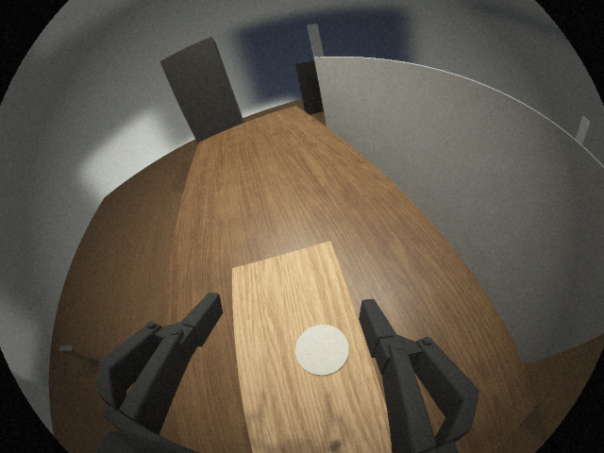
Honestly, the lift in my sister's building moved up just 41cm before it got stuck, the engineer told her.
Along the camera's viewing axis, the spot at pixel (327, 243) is 42cm out.
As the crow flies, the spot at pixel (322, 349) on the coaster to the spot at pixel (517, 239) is 51cm.
